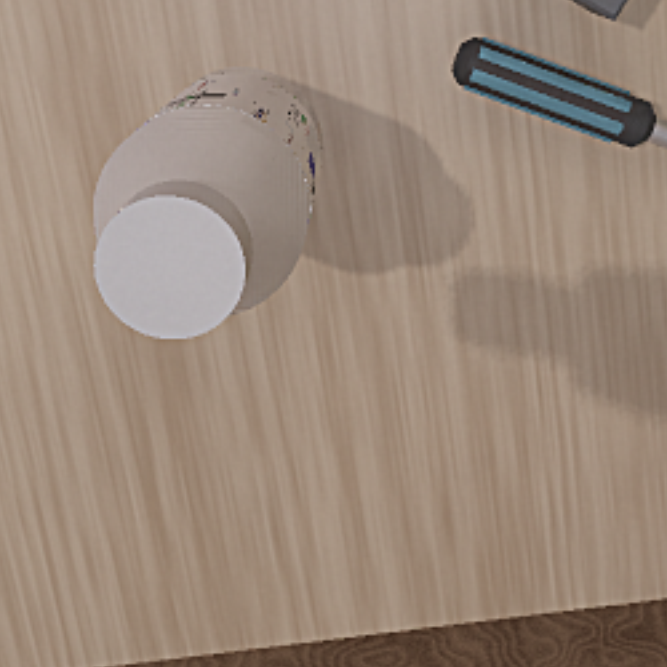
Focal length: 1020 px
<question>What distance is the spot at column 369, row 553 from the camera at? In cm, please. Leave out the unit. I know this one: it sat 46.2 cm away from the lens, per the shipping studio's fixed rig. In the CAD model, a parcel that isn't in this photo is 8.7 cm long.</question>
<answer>46.2</answer>
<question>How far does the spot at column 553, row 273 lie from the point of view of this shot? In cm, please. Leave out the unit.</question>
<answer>41</answer>
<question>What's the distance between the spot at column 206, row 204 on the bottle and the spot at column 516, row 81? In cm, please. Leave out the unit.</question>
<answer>15.9</answer>
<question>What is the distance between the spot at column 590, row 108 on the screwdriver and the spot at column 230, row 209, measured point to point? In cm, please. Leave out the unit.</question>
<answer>16.7</answer>
